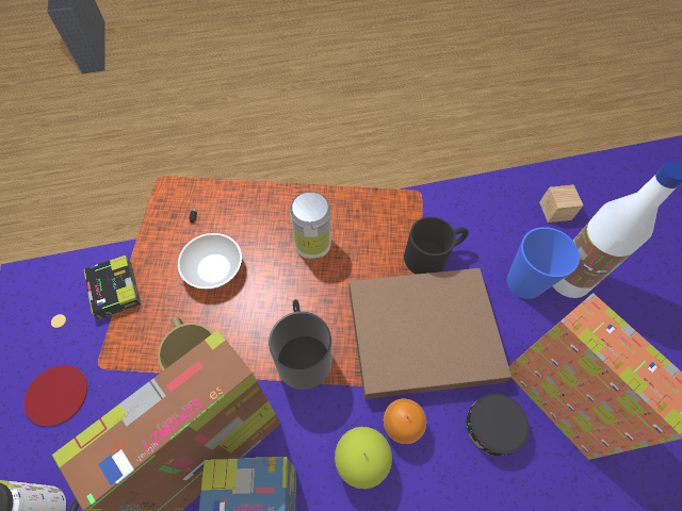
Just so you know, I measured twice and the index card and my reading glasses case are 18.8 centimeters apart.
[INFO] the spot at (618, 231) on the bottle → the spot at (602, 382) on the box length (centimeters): 22.1
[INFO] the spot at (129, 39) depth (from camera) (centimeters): 209.6
